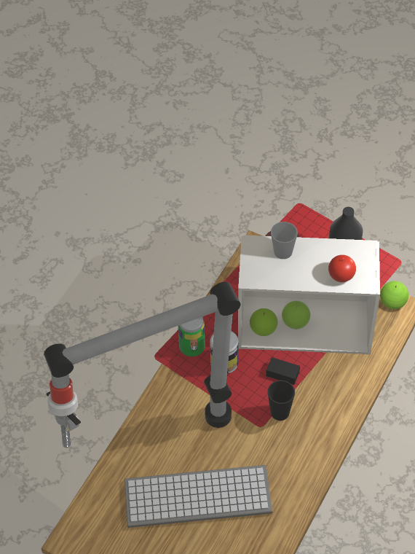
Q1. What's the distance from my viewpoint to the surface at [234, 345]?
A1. 3.32 m

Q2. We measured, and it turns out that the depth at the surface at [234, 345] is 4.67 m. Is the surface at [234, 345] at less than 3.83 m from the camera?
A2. nope

